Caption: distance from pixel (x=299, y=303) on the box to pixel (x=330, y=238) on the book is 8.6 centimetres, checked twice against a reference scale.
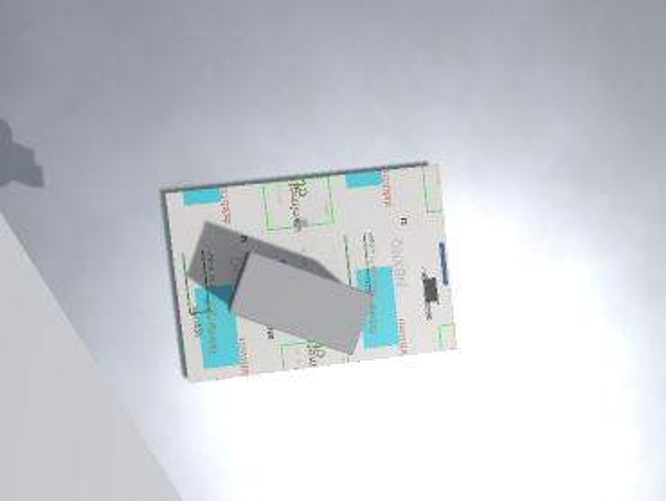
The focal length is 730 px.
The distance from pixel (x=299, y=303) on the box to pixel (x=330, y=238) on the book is 8.6 centimetres.
